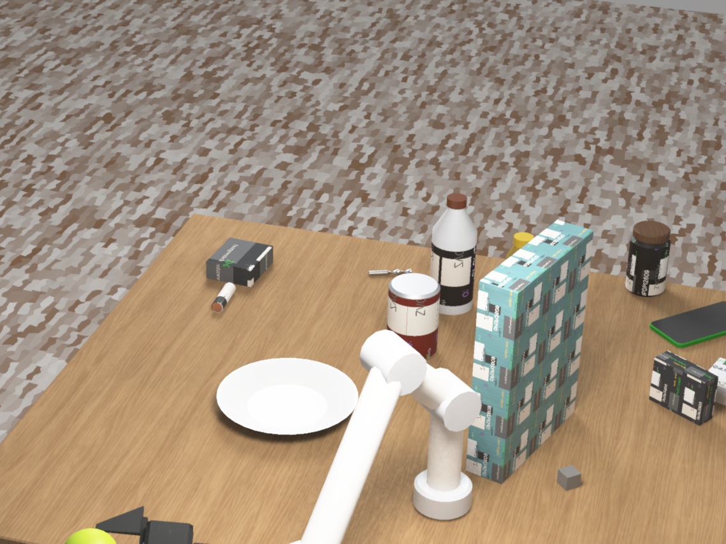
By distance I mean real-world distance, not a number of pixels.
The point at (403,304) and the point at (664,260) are 0.46 m apart.
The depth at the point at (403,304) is 2.23 m.
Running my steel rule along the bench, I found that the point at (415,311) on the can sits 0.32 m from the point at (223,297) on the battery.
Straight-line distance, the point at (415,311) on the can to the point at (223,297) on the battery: 0.32 m.
